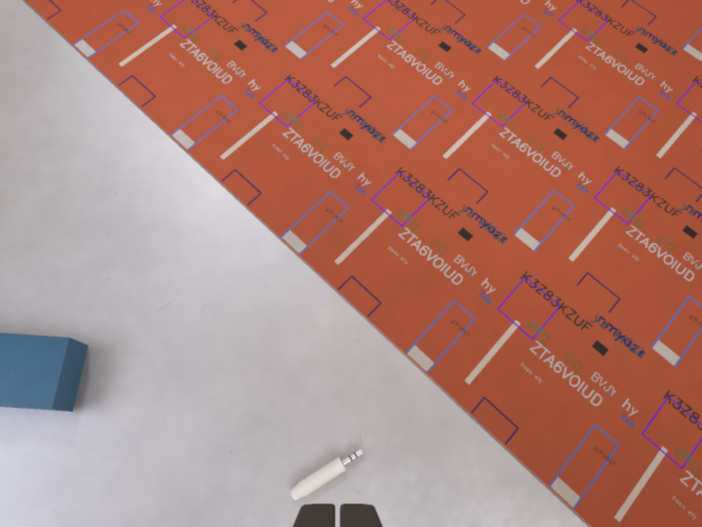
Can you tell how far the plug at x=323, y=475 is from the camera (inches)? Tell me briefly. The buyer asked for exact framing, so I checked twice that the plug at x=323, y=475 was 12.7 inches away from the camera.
It's 12.7 inches, as stated.
